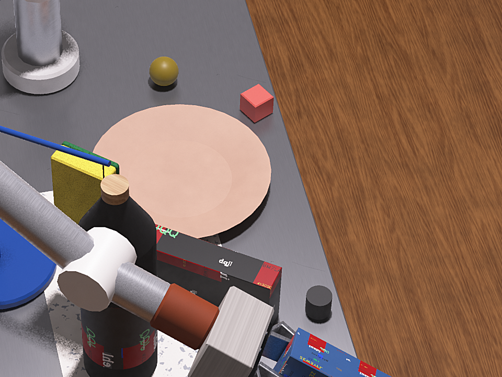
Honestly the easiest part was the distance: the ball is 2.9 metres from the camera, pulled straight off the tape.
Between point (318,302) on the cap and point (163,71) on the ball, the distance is 0.5 metres.
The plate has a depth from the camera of 2.8 metres.
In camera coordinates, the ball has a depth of 2.9 metres.
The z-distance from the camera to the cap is 2.6 metres.
